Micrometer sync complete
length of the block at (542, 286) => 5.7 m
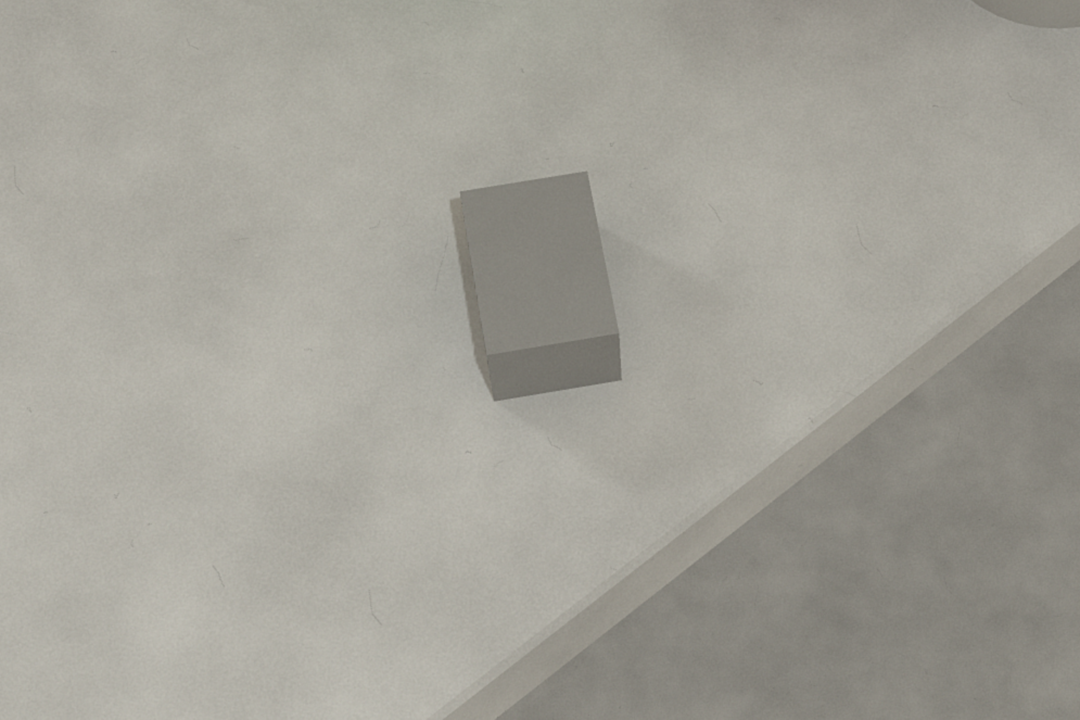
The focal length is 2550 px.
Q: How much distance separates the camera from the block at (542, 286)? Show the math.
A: 5.7 m can't be right, so I'll go by the picture.
True size ~ 5.7 cm
Edges: (525, 181), (560, 390)
Size in the image = sqrt((560 - 525)**2 + (390 - 181)**2) = 212 px
Depth = focal length * true size / size in the image = 2550 * 5.7 / 212 = 68.6 cm
